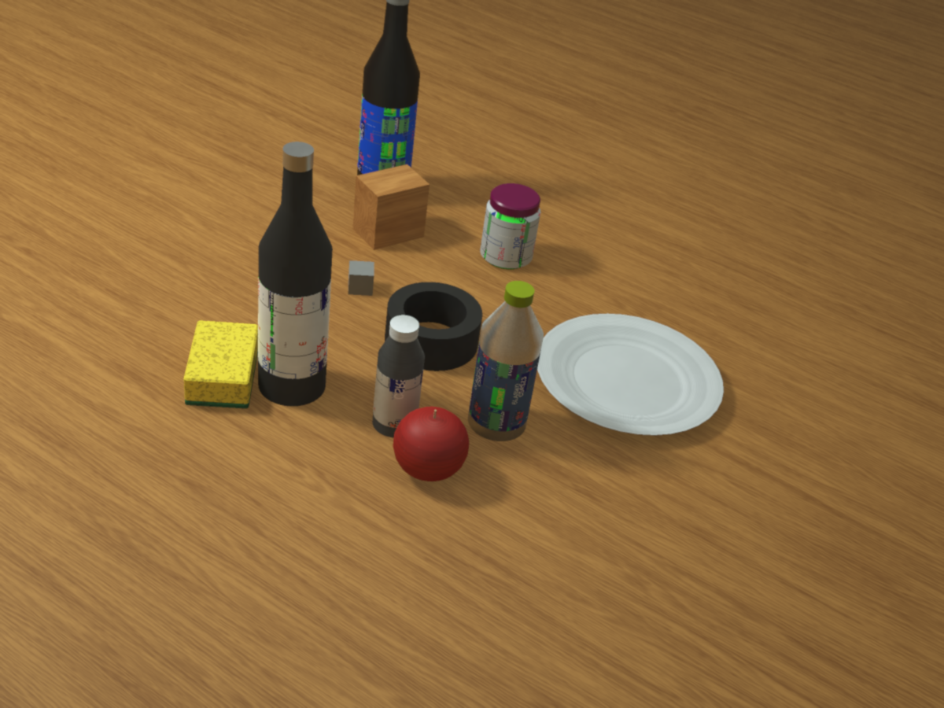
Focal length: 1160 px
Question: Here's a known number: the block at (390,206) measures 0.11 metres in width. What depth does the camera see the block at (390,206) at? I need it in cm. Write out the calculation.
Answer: Actual size ≈ 11.0 cm (your figure)
Edge pixels: (354, 205), (426, 209)
Size in the image = sqrt((426 - 354)^2 + (209 - 205)^2) = 72 px
Distance = focal length * actual size / size in the image = 1160 * 11.0 / 72 = 177.2 cm
